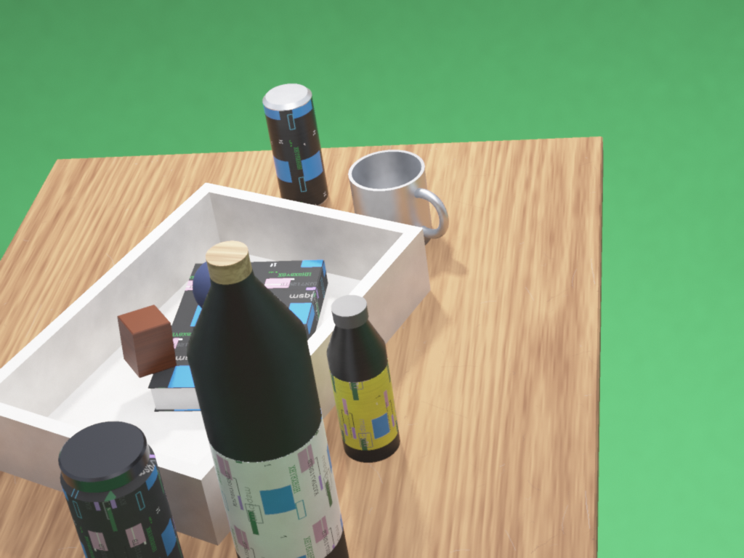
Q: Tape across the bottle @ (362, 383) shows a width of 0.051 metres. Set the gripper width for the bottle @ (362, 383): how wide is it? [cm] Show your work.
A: True size = 5.1 cm (from the question)
Answer: 5.1 cm
